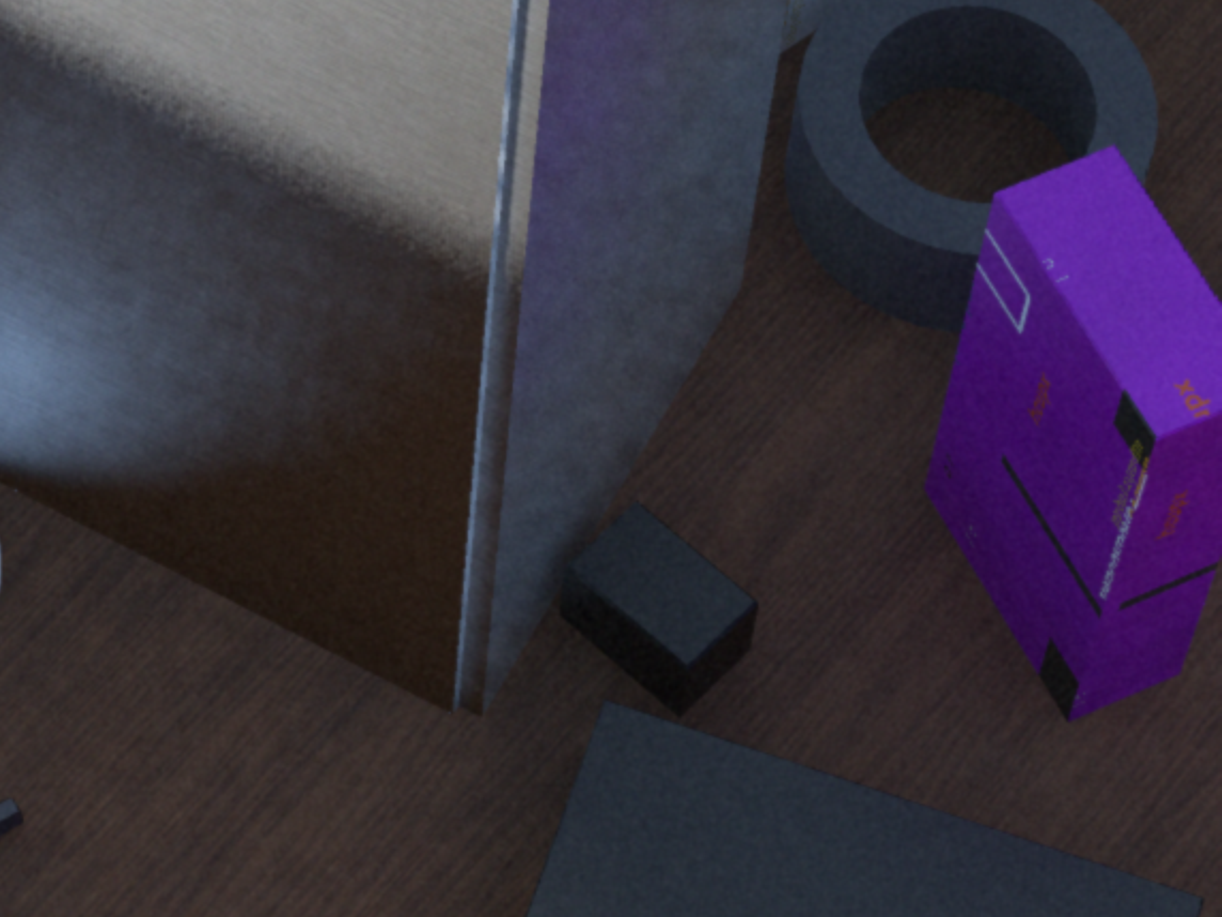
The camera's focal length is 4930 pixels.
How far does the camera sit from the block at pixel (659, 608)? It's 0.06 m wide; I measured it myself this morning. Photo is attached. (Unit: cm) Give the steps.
True size ~ 6.0 cm, as given
Edge pixels: (587, 547), (730, 669)
Size in the image = sqrt((730 - 587)**2 + (669 - 547)**2) = 188 px
Distance = focal length * true size / size in the image = 4930 * 6.0 / 188 = 157.3 cm
